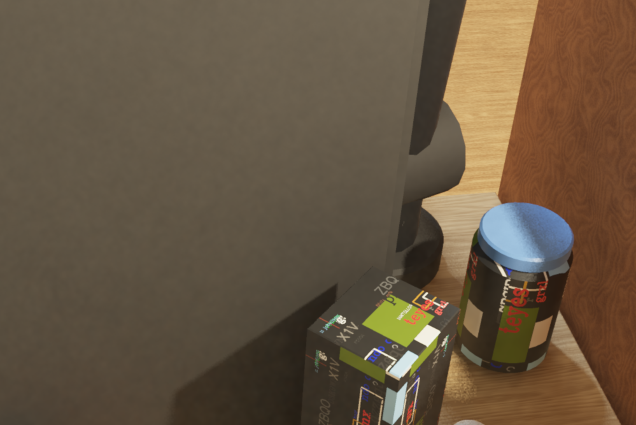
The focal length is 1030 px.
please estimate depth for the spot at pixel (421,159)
89.9 centimetres
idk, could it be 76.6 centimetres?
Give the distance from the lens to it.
89.9 centimetres
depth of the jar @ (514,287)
83.2 centimetres
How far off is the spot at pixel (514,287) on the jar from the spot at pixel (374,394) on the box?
23.5 centimetres
